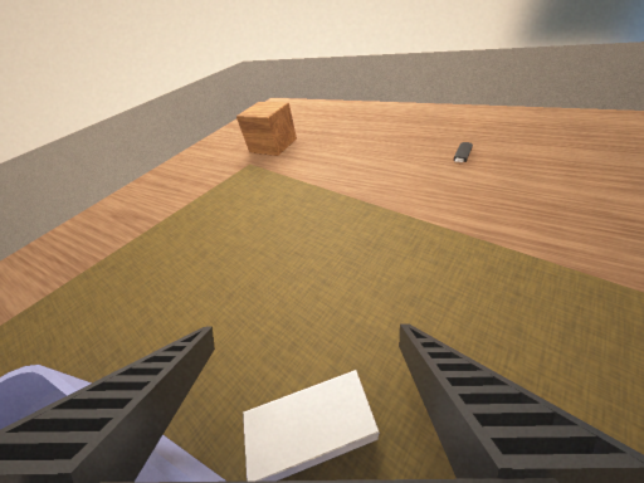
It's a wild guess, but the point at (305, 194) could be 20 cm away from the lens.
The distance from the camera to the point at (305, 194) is 25.7 cm.
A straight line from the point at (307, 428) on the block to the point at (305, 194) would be 20 cm long.
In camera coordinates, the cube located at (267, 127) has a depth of 30.4 cm.
